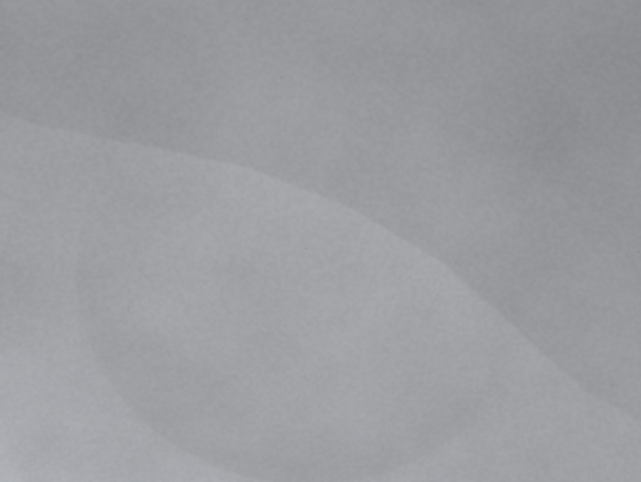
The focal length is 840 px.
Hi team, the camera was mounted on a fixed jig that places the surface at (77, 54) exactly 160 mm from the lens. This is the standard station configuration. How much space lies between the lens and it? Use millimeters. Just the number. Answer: 160
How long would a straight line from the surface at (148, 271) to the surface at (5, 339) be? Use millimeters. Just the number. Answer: 35
